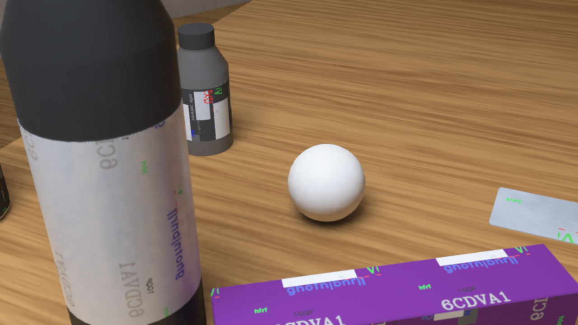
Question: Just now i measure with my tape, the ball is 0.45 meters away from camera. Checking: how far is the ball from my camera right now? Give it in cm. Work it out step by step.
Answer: Distance: about 45.0 cm (from the question)
No estimate is needed, so the answer is 45.0 cm.
